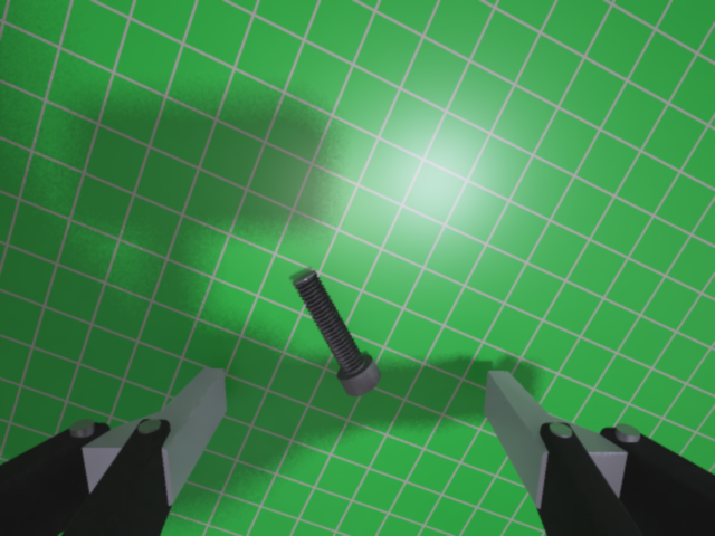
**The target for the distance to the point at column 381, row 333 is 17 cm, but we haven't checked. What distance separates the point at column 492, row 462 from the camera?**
Around 13.6 cm

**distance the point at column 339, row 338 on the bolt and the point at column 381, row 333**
Around 1.7 cm

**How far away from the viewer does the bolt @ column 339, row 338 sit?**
Around 11.3 cm

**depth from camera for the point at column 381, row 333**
Around 12.4 cm

